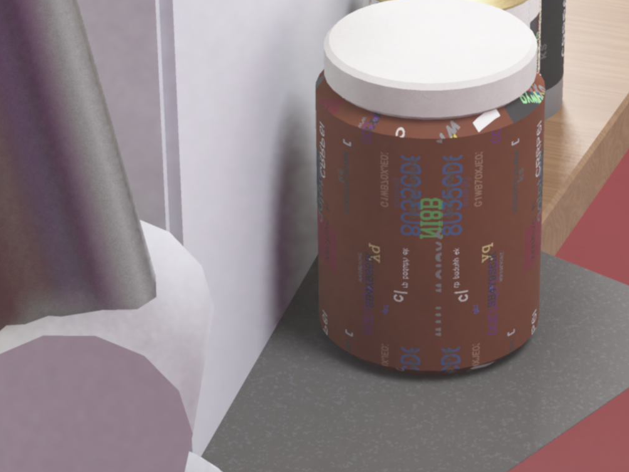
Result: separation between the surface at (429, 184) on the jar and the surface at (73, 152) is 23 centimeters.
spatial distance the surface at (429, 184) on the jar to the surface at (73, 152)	23 centimeters.
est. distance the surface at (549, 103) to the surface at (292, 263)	21 centimeters.
